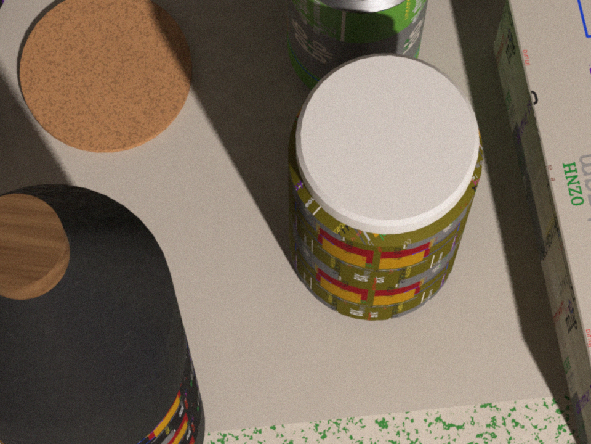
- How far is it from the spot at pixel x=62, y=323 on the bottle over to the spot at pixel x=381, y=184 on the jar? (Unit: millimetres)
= 188
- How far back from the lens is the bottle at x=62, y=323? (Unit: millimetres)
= 594
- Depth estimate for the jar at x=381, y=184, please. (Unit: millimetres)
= 738
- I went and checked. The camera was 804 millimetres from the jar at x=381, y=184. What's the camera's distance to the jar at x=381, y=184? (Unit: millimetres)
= 804
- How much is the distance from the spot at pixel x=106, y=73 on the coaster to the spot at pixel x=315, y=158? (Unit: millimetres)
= 222
